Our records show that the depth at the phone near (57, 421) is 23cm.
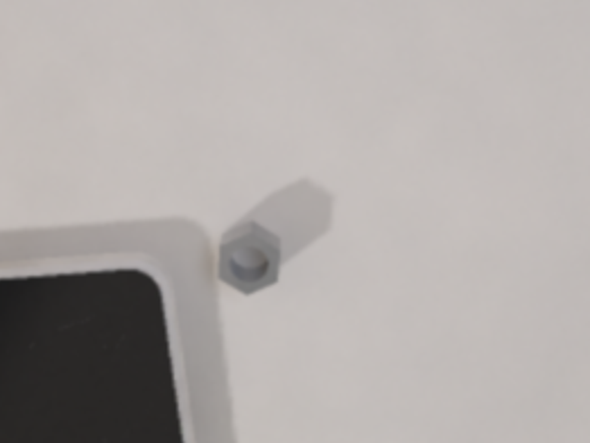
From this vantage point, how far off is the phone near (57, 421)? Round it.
23cm
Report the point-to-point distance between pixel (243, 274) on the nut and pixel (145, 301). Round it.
3cm
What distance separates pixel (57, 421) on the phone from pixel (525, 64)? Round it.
16cm
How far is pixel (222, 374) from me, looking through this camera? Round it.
23cm
